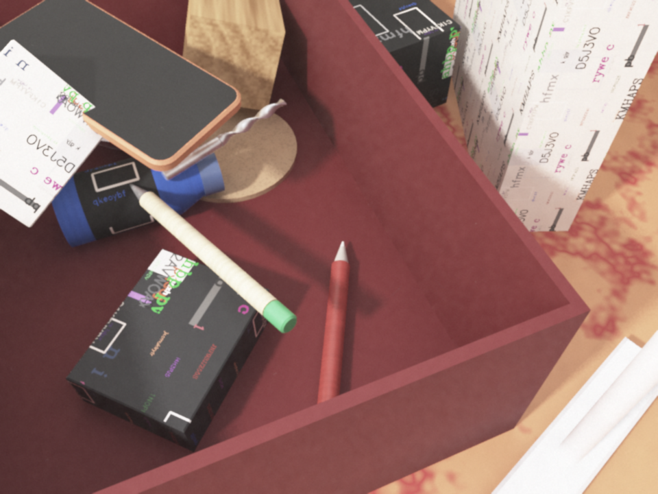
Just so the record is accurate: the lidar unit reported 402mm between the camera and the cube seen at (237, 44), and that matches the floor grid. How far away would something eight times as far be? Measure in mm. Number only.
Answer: 3216
